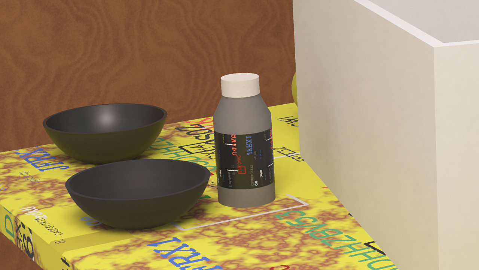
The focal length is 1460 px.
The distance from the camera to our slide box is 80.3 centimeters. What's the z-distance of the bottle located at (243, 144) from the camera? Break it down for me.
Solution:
Physical span: about 4.5 cm
Endpoints: (214, 141), (272, 138)
Apparent span = sqrt((272 - 214)^2 + (141 - 138)^2) = 58 px
Distance from the camera = focal length * physical span / apparent span = 1460 * 4.5 / 58 = 113.3 cm
